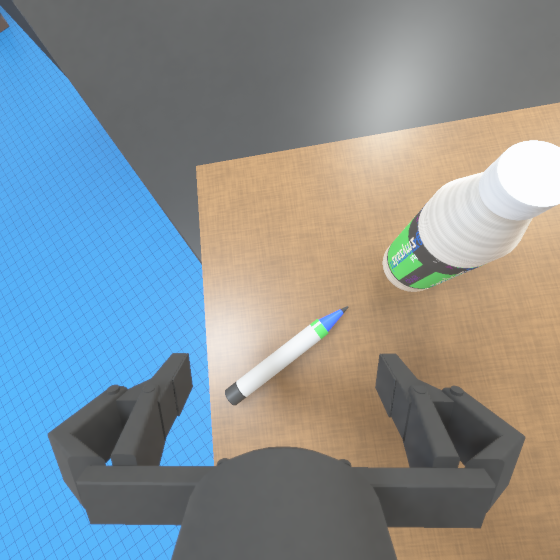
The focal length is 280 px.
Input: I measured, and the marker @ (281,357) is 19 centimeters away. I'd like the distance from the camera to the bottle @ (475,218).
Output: approximately 11.1 centimeters
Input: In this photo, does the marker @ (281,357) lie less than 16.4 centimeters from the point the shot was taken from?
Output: no
